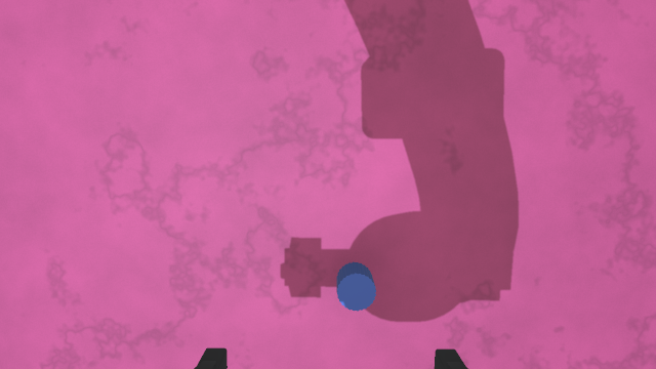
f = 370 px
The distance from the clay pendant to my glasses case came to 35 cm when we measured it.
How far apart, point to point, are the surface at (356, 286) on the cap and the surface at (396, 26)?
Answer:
about 15.9 cm
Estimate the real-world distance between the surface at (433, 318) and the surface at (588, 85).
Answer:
about 17.5 cm
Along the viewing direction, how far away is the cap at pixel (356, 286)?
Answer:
about 21.9 cm
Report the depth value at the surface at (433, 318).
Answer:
about 24.3 cm
